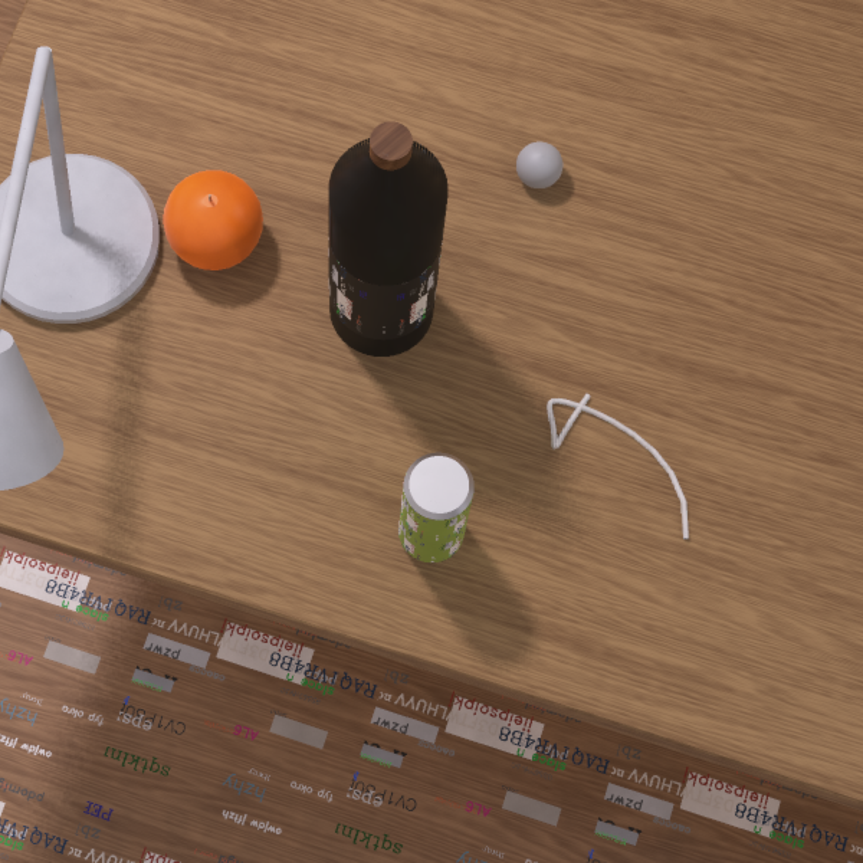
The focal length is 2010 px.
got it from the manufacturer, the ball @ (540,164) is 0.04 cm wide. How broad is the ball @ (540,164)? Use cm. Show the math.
0.04 cm can't be right, so I'll go by the picture.
Depth ≈ 169.8 cm
Edges: (517, 165), (561, 165)
Size in pixels = 561 - 517 = 44 px
Physical size = depth × size in pixels / focal length = 169.8 × 44 / 2010 = 3.7 cm
